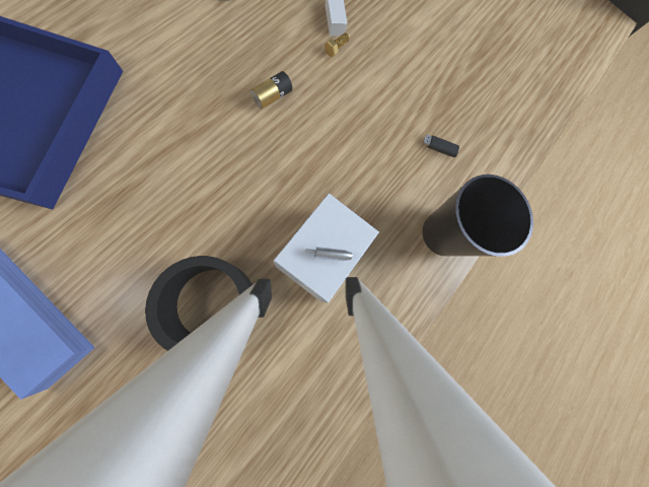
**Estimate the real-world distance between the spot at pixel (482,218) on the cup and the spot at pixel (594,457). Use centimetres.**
~145.2 cm

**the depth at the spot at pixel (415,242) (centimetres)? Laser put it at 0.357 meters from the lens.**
35.7 cm

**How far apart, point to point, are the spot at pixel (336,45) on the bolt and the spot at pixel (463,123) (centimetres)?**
~22.3 cm

